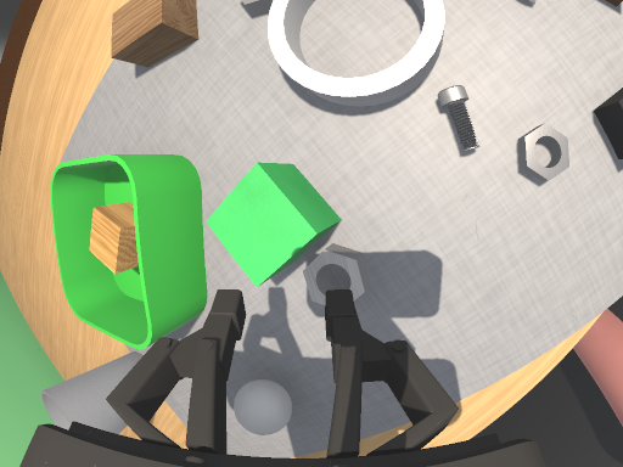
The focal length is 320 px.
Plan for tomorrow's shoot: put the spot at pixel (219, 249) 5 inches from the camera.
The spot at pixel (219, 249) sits 8.6 inches from the camera.
